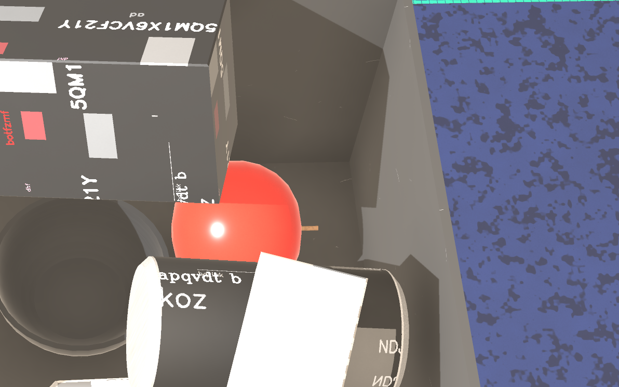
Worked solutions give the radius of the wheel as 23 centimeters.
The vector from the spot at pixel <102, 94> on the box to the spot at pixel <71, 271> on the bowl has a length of 19 centimeters.
